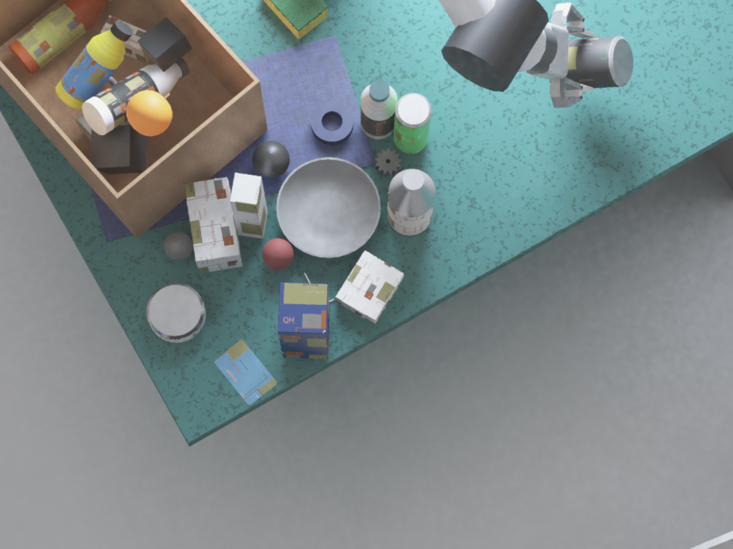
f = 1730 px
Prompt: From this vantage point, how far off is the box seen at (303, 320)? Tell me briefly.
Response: Roughly 2.38 m.

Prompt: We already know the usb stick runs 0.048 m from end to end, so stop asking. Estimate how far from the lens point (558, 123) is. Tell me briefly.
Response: 2.65 m from the camera.

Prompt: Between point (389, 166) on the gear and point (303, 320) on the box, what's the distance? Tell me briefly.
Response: About 0.34 m.

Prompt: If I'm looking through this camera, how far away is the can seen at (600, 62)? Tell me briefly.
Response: The depth is 2.51 m.

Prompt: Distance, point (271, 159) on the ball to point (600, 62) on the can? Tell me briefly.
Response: Looks like 0.51 m.

